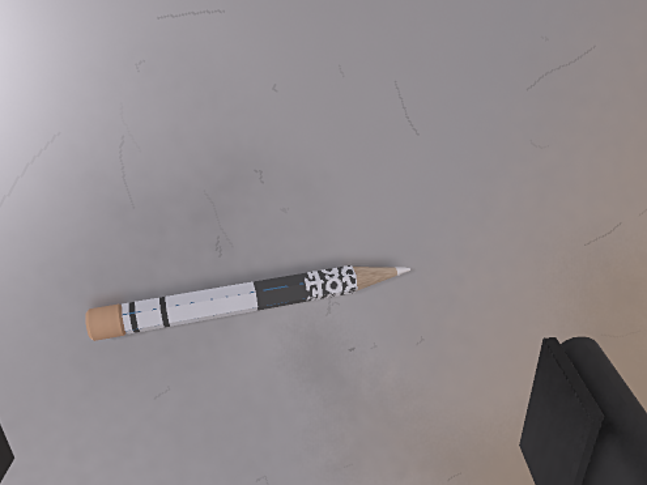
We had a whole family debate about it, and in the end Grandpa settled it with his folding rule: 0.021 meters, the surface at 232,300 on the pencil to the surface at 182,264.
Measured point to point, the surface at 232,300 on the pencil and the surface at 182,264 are 0.021 meters apart.
